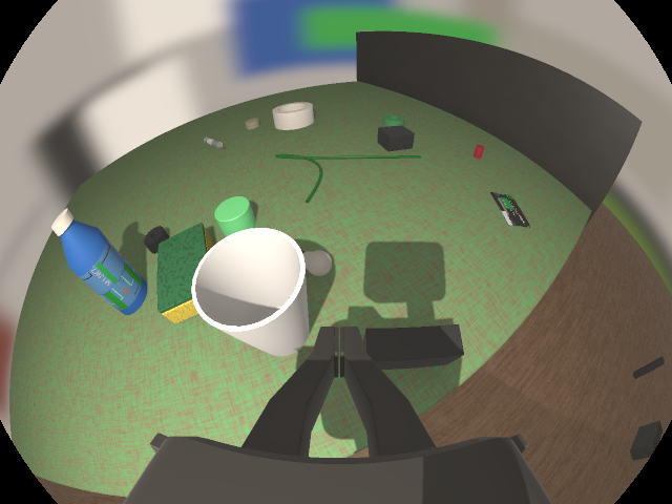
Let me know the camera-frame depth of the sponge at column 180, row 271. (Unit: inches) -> 8.9
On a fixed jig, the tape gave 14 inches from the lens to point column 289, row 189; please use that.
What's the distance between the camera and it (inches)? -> 14
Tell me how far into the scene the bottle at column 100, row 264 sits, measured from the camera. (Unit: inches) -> 6.4
